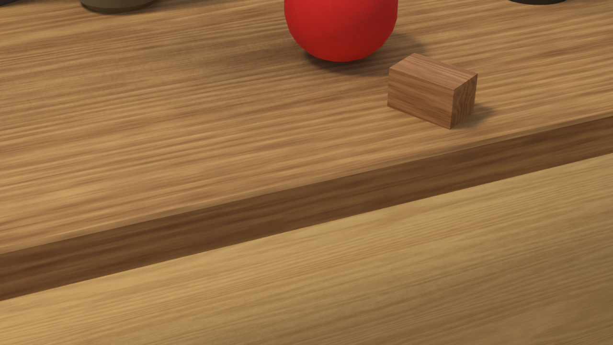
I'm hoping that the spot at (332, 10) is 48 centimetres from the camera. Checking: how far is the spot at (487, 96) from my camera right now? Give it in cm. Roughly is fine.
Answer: I'd say 51 centimetres.
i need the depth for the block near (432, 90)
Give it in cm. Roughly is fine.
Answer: About 47 centimetres from the camera.
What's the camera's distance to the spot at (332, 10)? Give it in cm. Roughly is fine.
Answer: 51 centimetres.
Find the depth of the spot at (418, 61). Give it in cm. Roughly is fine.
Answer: 49 centimetres, roughly.
